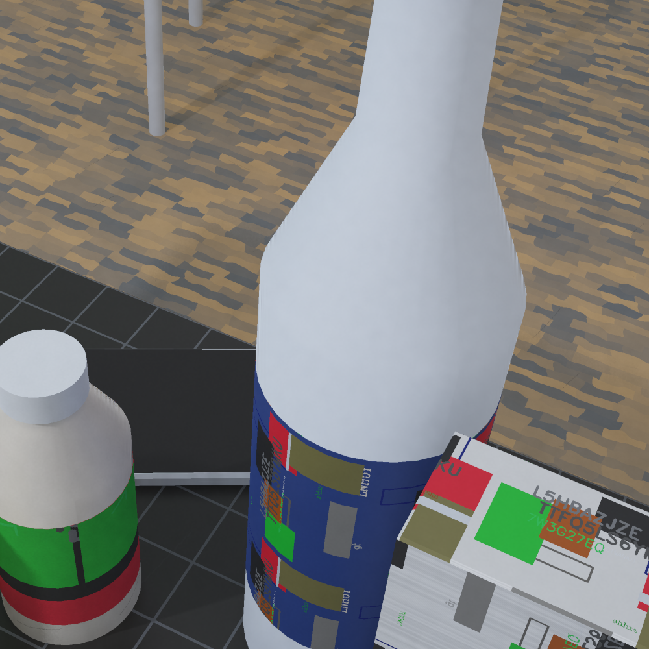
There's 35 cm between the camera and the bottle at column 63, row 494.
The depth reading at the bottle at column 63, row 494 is 35 cm.
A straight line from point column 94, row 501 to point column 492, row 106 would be 174.9 cm long.
